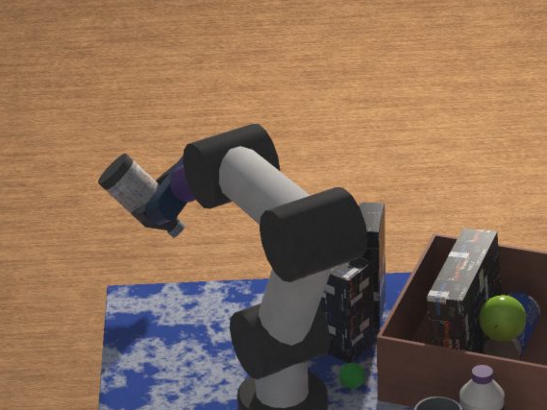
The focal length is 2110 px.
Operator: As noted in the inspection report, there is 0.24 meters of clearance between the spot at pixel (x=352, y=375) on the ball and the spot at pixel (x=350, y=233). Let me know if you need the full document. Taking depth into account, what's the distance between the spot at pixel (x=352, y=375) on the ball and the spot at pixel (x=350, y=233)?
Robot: 0.24 meters
